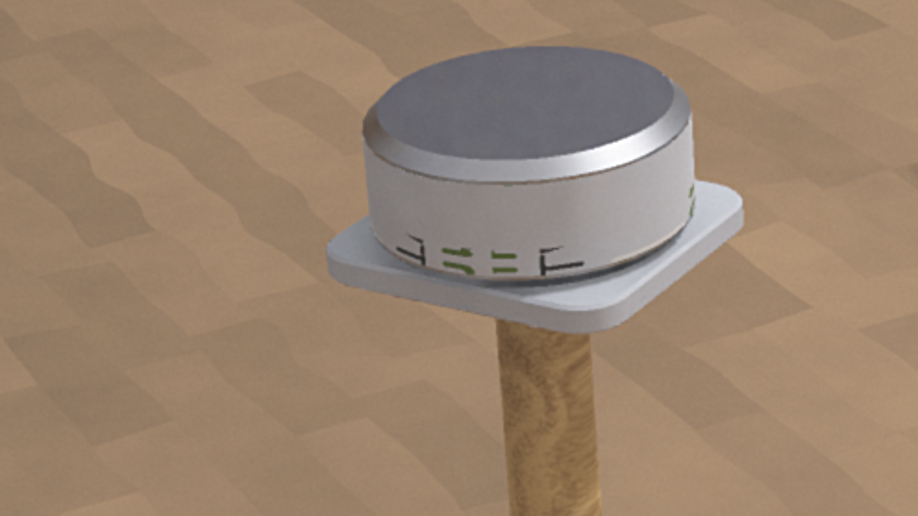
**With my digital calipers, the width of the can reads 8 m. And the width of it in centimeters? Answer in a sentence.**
Roughly 8 centimeters. The 8 m figure must have the wrong number or unit.

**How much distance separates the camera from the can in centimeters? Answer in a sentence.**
Its depth is about 86 centimeters.

